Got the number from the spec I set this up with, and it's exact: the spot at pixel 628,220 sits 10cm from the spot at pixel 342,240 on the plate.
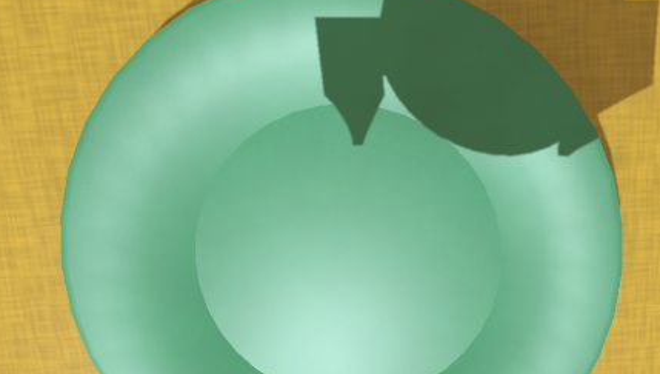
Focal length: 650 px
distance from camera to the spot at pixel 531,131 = 21cm
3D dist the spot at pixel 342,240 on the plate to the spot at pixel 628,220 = 10cm
